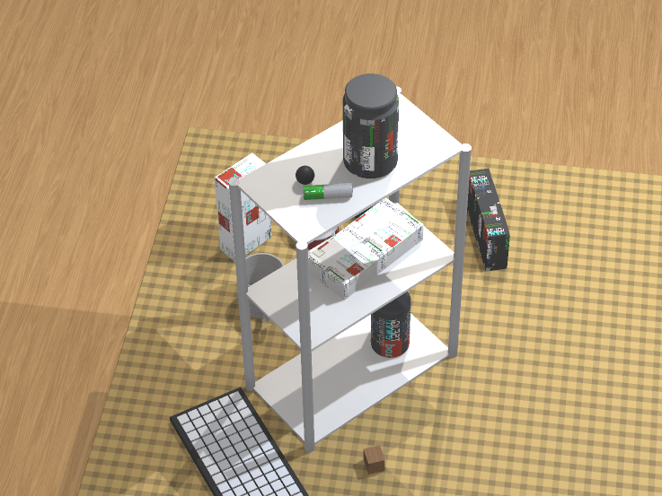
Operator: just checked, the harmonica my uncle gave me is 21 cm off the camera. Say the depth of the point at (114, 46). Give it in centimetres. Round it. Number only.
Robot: 458
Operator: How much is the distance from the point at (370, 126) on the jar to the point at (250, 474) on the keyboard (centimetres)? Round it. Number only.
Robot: 65
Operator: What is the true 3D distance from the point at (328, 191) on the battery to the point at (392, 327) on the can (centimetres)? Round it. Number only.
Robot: 45
